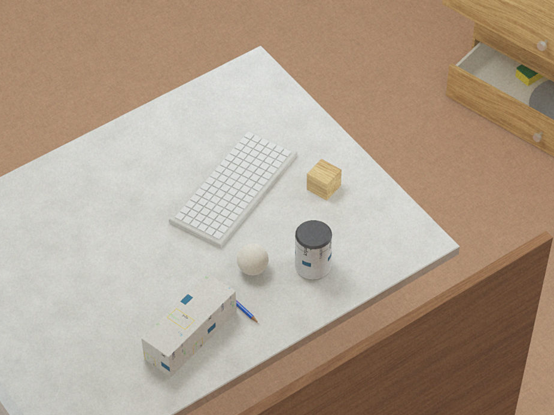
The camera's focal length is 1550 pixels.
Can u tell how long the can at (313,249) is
0.12 metres
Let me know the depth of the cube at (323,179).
3.24 metres
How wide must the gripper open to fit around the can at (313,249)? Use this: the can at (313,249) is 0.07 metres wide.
0.07 metres
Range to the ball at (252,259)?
2.99 metres
